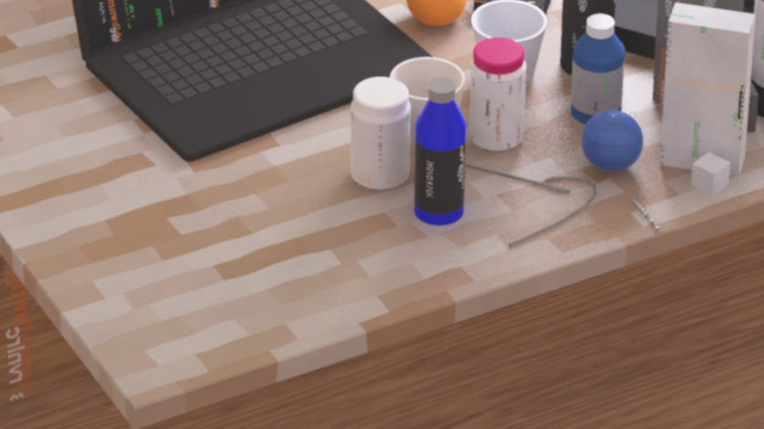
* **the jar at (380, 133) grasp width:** 6 cm
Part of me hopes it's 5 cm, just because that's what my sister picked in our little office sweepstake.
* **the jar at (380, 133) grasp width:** 6 cm
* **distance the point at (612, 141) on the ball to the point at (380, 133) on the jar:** 25 cm
